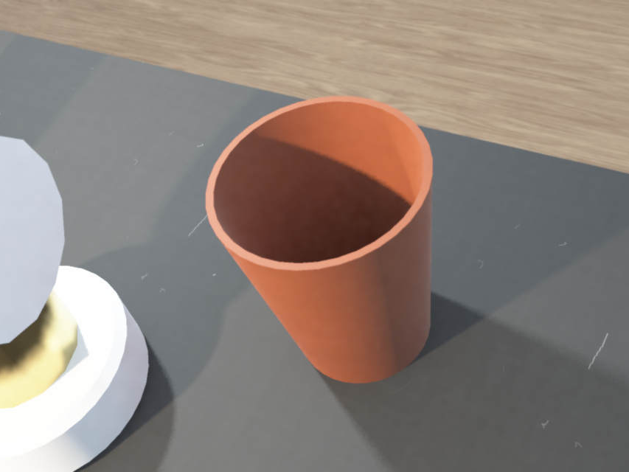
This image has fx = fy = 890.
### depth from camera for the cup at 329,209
15.5 inches

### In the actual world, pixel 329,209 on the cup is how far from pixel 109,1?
81.1 inches

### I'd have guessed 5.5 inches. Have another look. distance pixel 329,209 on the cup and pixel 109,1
81.1 inches

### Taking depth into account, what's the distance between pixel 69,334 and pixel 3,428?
1.8 inches

